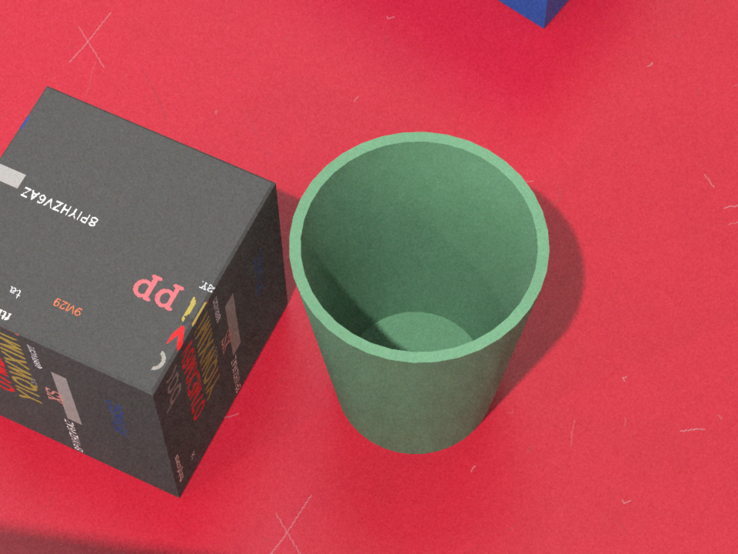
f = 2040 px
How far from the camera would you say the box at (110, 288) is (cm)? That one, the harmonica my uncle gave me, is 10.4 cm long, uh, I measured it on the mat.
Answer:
53.9 cm
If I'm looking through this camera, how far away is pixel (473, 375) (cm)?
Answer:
53.8 cm
